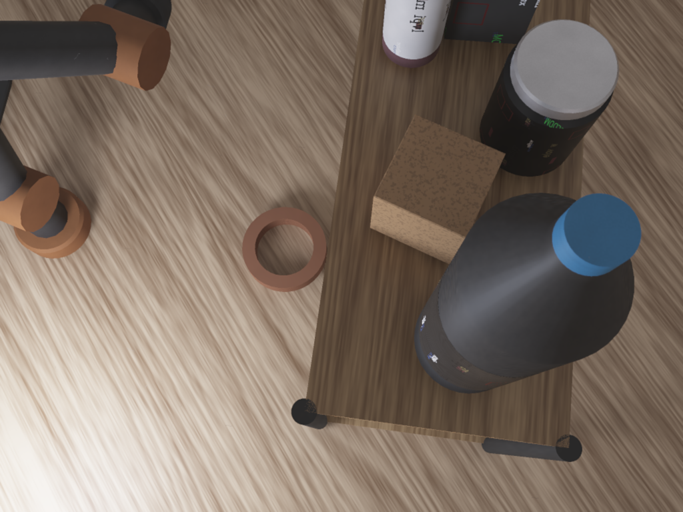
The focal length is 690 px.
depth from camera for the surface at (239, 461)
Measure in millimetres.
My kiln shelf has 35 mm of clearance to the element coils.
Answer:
The camera is 842 mm from the surface at (239, 461).
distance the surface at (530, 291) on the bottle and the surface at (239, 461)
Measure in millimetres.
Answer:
It comes to 625 mm.
